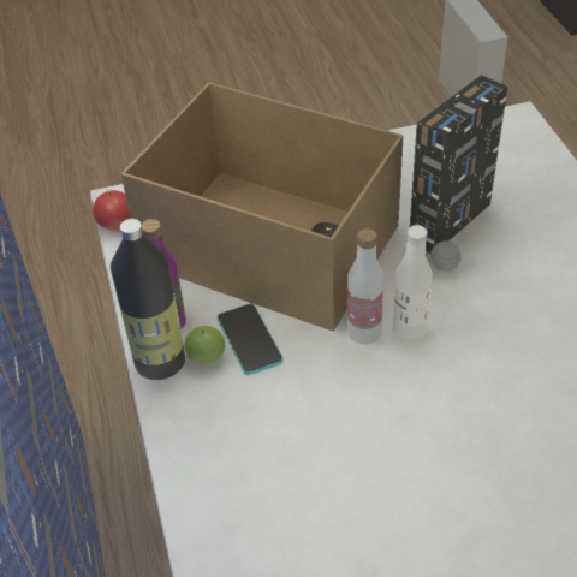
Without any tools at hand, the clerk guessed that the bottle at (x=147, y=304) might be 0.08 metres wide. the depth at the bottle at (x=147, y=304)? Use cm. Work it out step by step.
Physical size ~ 8.7 cm
Edges: (119, 306), (174, 292)
Size in the image = sqrt((174 - 119)**2 + (306 - 292)**2) = 57 px
Focal length ~ 960 px
Distance from the camera = focal length * physical size / size in the image = 960 * 8.7 / 57 = 146.5 cm
